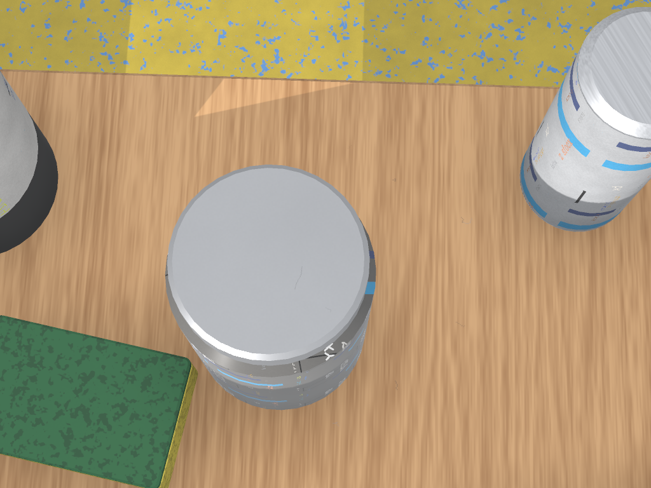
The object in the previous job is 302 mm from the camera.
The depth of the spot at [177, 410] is 478 mm.
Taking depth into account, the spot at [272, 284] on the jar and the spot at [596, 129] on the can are 135 mm apart.
